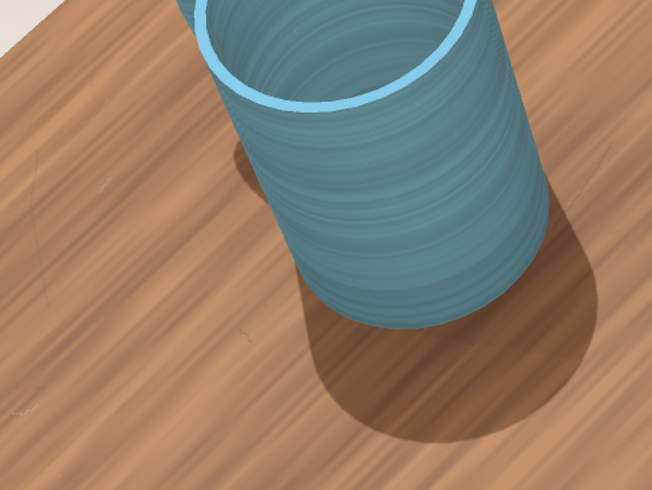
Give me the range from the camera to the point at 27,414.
approx. 75 cm
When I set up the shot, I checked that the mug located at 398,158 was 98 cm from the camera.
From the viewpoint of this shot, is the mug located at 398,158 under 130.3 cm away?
yes
